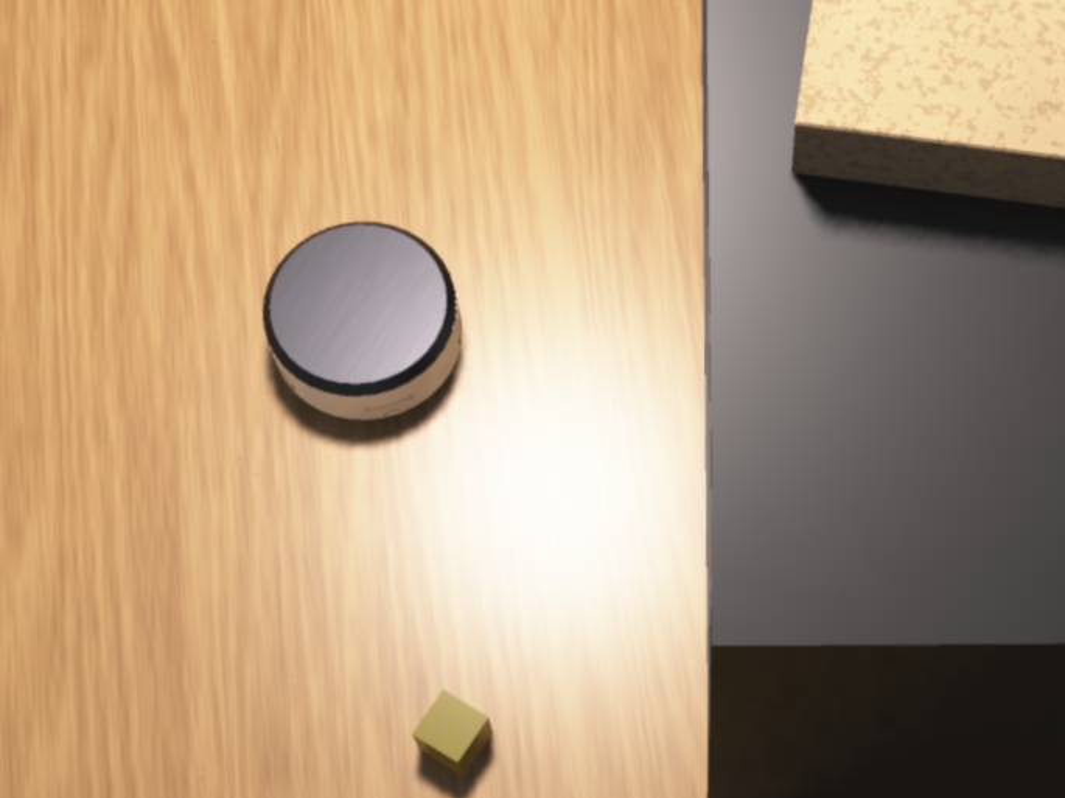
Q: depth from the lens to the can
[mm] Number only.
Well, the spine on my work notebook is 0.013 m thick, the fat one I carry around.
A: 988
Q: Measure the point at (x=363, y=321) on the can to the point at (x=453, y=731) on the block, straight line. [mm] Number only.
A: 188
